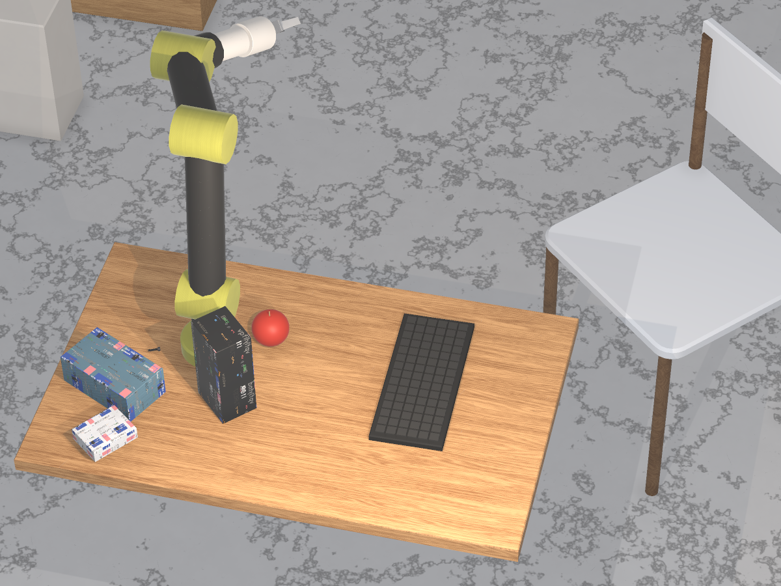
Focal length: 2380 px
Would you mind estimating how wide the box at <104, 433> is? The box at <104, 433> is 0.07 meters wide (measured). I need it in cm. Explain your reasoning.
Physical span ~ 7.0 cm (given)
There's nothing to calculate: the width is 7.0 cm.
